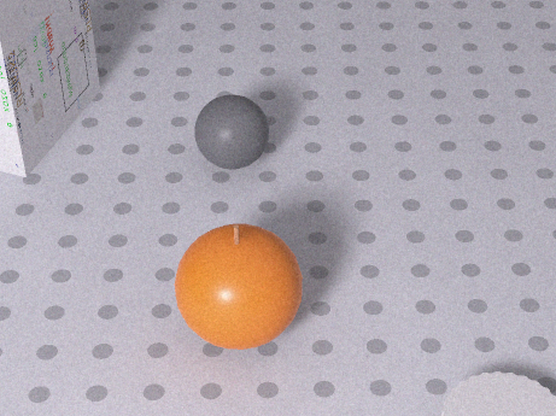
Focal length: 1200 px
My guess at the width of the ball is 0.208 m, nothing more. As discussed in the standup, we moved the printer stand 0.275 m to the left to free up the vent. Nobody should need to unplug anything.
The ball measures 0.041 m across.
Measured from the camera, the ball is 0.669 m away.
